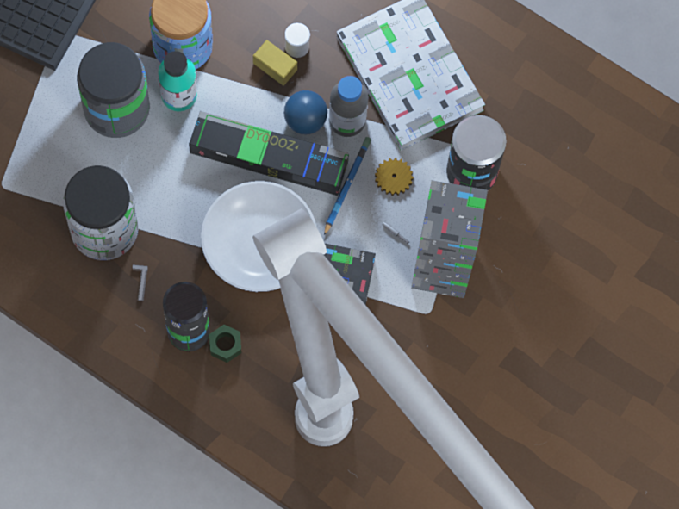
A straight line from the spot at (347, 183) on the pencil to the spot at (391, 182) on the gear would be 0.2 feet long.
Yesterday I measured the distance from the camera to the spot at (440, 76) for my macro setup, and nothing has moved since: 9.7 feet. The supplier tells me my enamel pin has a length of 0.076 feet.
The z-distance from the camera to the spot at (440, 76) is 9.7 feet.
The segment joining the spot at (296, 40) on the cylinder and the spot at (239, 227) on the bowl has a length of 0.8 feet.
